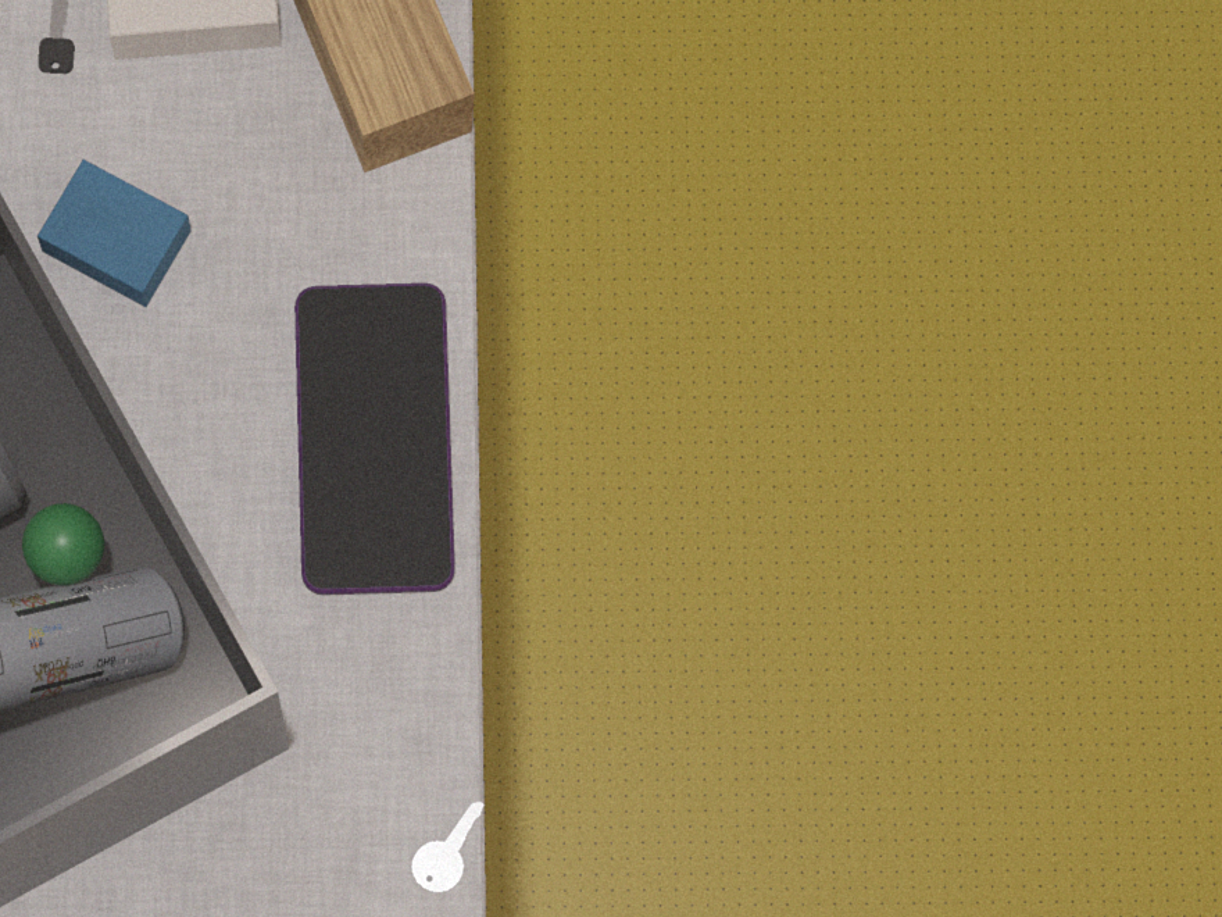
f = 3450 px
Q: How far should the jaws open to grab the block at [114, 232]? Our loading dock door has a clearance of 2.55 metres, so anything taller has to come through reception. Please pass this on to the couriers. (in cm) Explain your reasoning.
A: Depth ≈ 174.4 cm
Opposite edges: (56, 202), (171, 264)
Apparent span = √((171 - 56)² + (264 - 202)²) = 131 px
True span = depth · apparent span / focal length = 174.4 · 131 / 3450 = 6.6 cm
